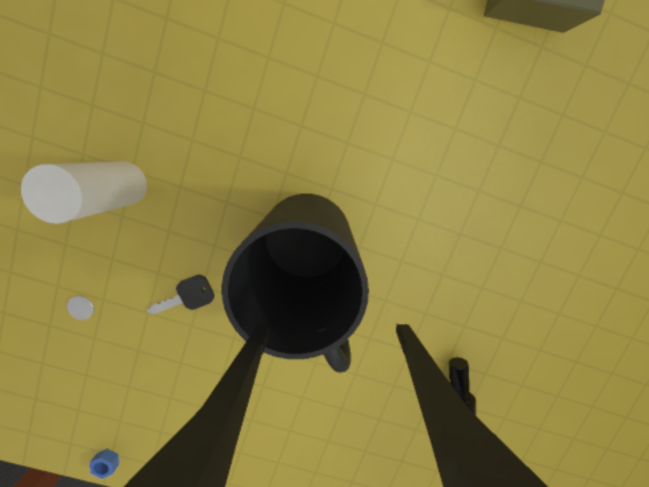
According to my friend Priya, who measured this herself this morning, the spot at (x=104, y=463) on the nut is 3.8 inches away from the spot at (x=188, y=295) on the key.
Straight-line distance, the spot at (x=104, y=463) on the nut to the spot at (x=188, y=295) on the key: 3.8 inches.
